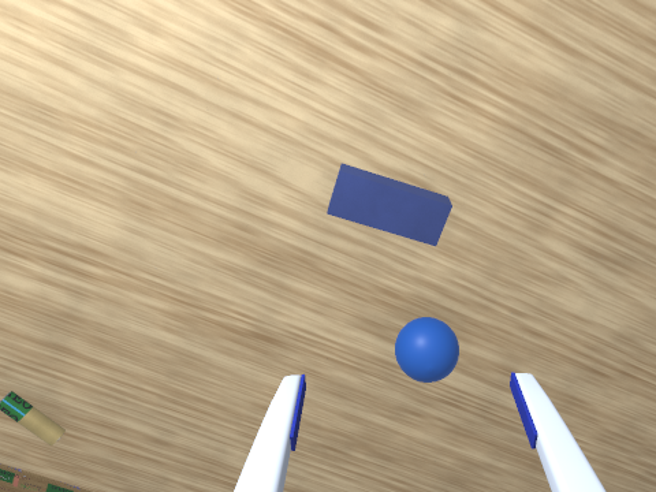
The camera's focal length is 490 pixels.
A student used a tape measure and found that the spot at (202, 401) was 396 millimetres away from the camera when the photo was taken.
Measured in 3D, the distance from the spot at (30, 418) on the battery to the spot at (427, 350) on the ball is 310 millimetres.
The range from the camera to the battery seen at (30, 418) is 399 millimetres.
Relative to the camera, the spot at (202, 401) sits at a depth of 396 millimetres.
